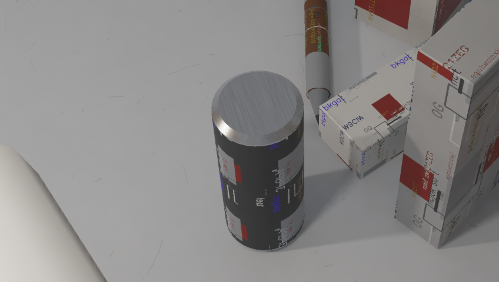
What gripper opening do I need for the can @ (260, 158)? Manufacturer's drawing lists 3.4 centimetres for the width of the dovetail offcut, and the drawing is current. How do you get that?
Depth ≈ 61.6 cm
Edge pixels: (217, 162), (303, 159)
Apparent size = √((303 - 217)² + (162 - 159)²) = 86 px
Focal length ≈ 1030 px
Real size = depth · apparent size / focal length = 61.6 · 86 / 1030 = 5.1 cm
